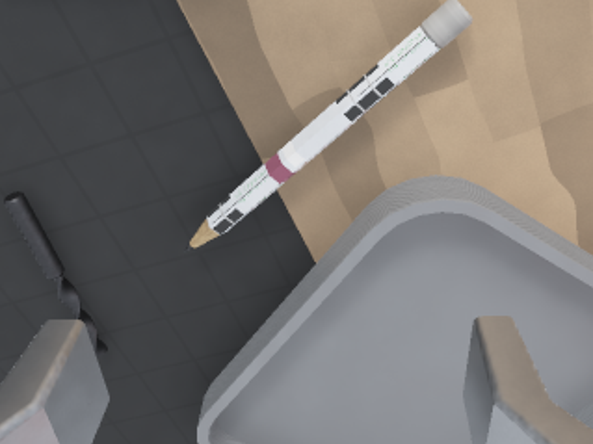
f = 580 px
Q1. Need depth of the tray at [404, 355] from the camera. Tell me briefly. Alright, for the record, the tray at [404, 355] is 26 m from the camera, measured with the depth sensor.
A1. Roughly 0.268 m. The 26 m figure must have the wrong number or unit.

